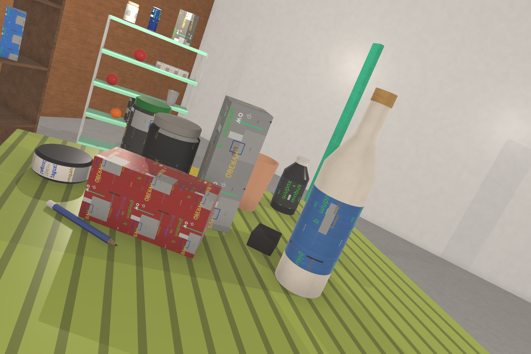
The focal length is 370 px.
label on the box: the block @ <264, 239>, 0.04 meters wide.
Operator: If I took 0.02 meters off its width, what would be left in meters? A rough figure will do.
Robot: 0.02 meters
